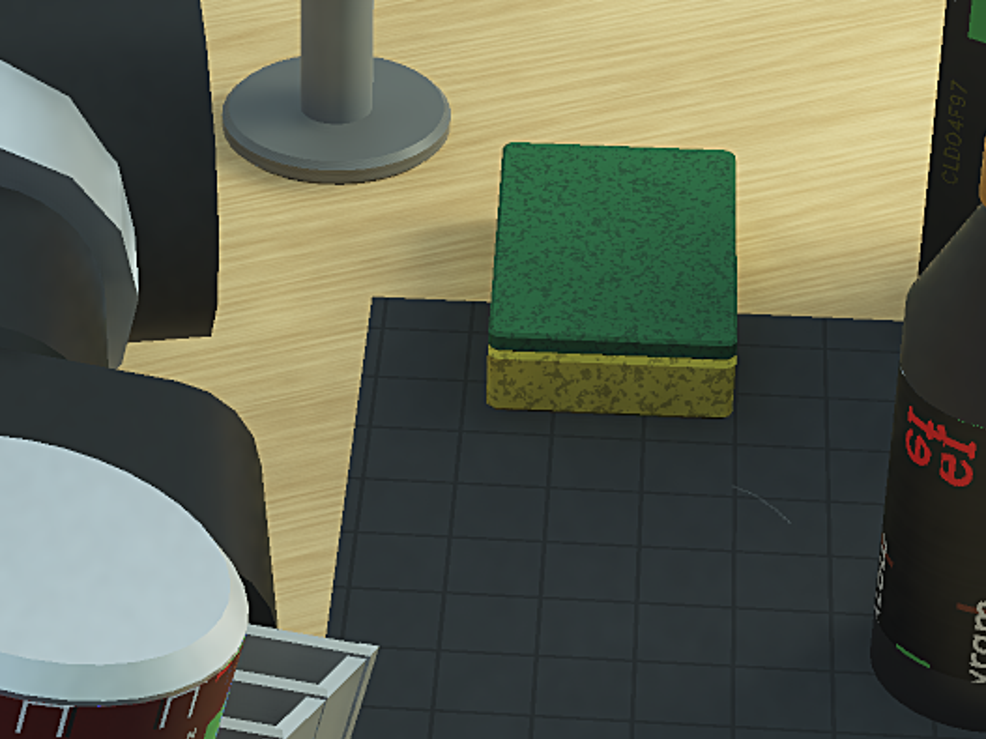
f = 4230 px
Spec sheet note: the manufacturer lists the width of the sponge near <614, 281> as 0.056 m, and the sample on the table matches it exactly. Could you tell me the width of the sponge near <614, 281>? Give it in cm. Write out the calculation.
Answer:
Physical size ≈ 5.6 cm, as given
No estimate is needed, so the answer is 5.6 cm.
